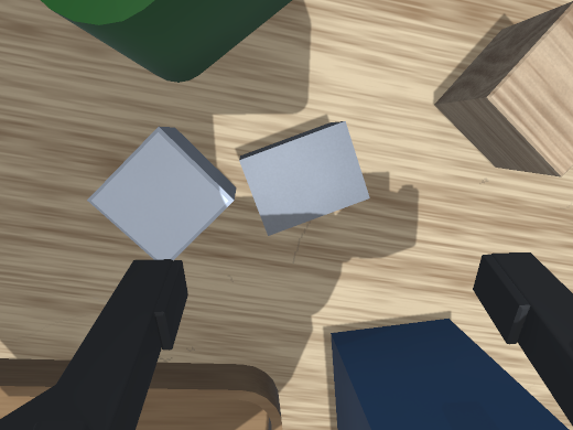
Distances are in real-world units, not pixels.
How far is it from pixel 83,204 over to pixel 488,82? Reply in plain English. That's roughly 15.5 centimetres.
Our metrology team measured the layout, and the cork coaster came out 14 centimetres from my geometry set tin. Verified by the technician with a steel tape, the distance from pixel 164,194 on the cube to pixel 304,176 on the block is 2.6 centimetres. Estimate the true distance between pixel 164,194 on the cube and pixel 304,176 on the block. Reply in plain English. Straight line: 2.6 centimetres.
